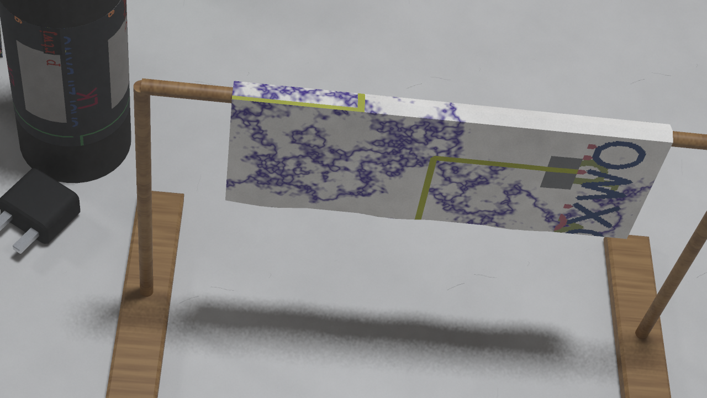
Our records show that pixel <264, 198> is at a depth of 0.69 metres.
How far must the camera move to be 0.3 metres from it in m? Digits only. 0.39
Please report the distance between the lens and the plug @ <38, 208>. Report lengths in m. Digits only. 0.804
